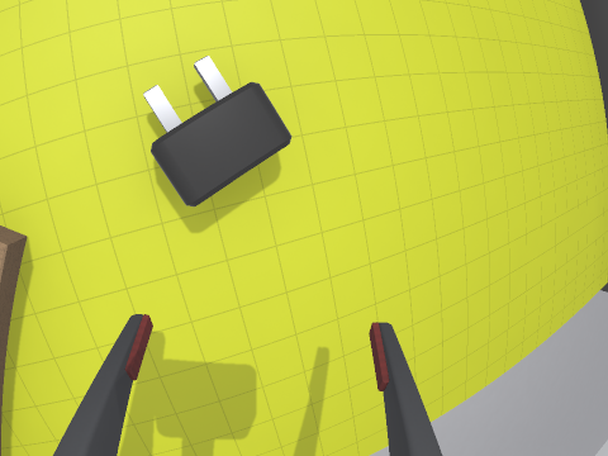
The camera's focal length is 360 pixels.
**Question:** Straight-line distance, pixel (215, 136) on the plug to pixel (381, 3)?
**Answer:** 119 millimeters.

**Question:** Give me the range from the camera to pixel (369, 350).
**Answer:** 184 millimeters.

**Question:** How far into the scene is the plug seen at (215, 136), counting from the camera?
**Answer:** 117 millimeters.

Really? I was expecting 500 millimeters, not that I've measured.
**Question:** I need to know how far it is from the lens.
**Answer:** 117 millimeters.

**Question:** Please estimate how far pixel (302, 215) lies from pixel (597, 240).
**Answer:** 315 millimeters.

